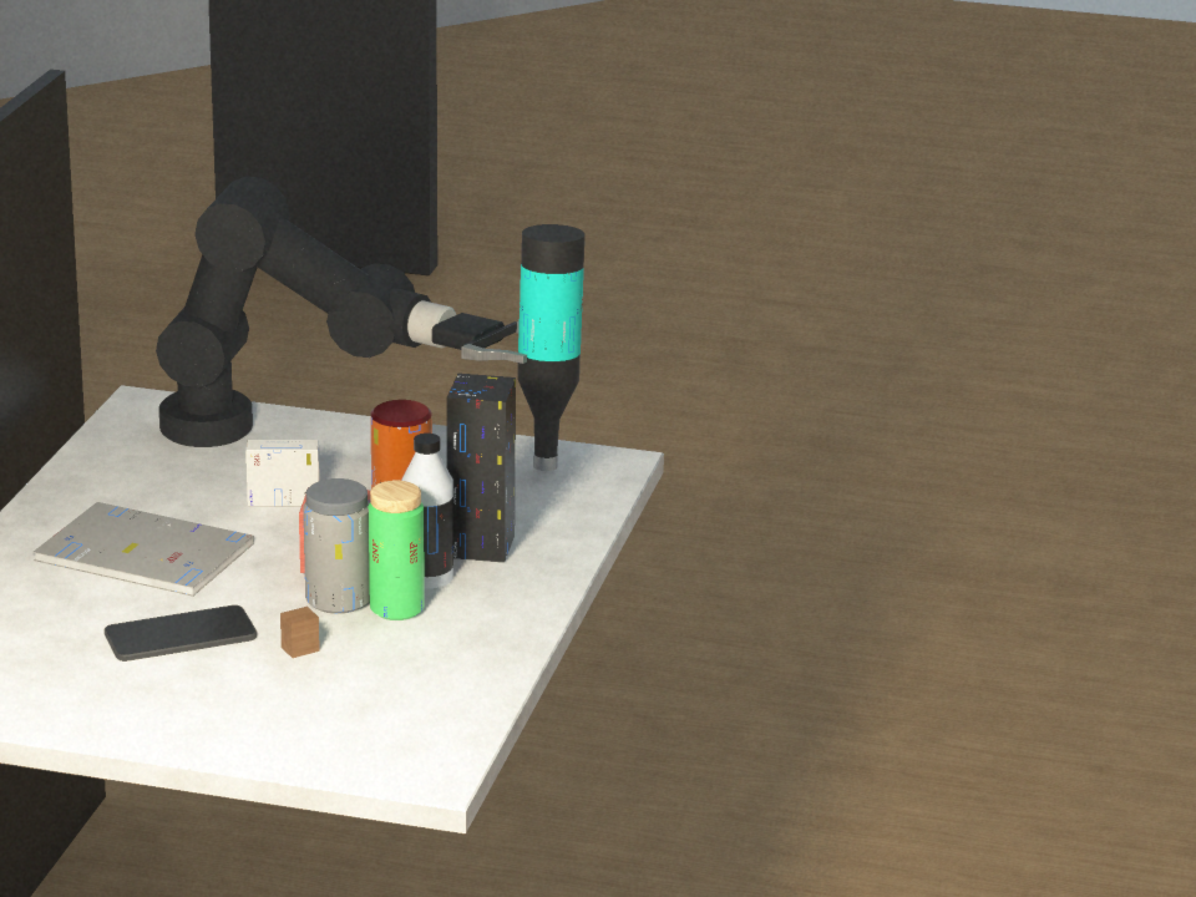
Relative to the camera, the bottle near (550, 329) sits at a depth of 12.7 feet.
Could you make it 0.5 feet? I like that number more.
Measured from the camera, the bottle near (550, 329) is 12.7 feet away.
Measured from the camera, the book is 12.3 feet away.
